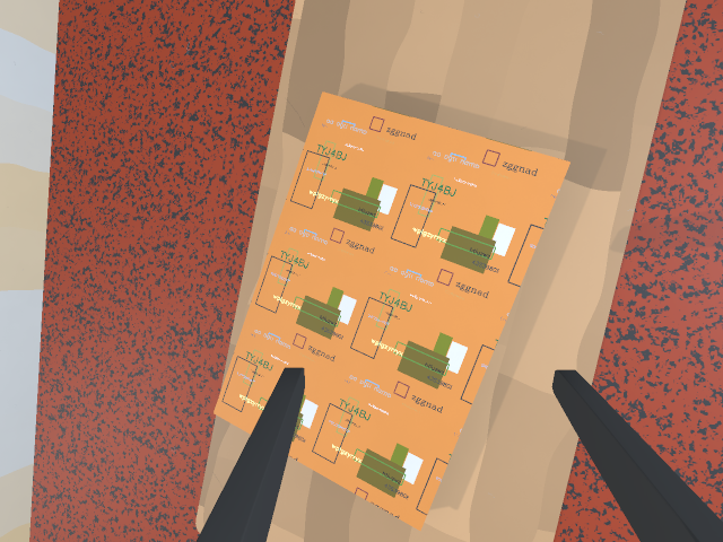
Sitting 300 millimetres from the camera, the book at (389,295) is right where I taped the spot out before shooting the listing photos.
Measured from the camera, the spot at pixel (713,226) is 253 millimetres away.
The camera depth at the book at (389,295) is 300 millimetres.
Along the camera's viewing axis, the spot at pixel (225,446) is 369 millimetres out.
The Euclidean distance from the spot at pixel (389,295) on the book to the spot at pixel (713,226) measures 215 millimetres.
